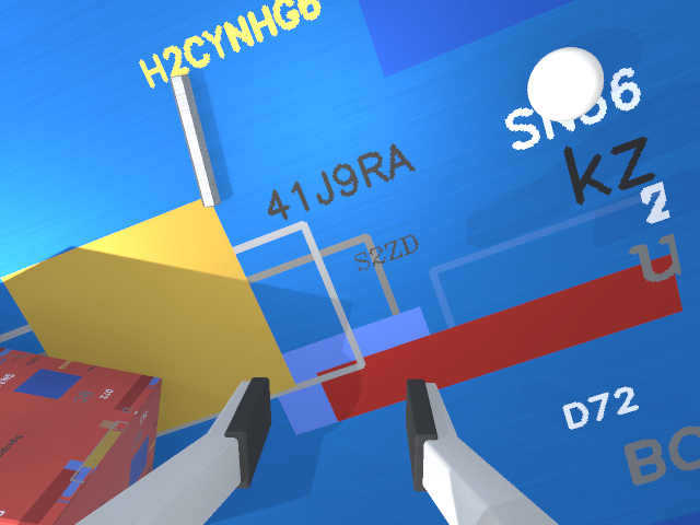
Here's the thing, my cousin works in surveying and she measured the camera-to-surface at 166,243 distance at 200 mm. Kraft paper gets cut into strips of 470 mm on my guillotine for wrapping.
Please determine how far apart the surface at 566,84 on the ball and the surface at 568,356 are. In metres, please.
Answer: 0.112 m
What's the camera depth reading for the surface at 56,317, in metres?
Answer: 0.21 m
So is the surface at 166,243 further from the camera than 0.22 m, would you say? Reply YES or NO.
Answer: NO
